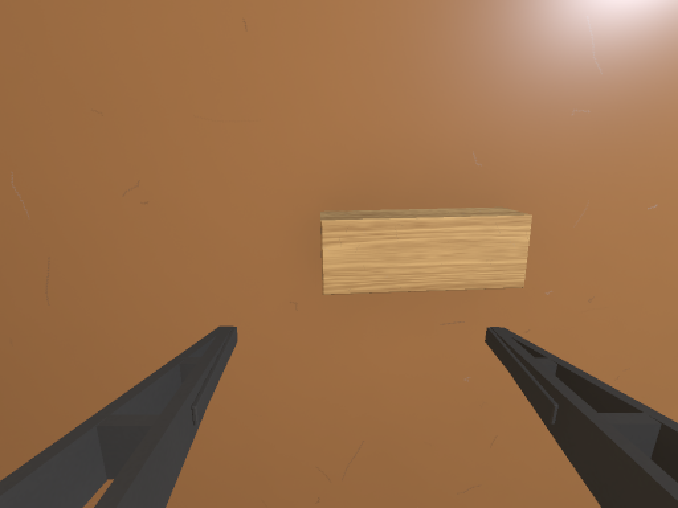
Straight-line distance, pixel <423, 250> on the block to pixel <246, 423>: 5.2 inches.
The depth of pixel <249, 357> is 7.3 inches.
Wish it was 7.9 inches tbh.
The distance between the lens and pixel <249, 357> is 7.3 inches.
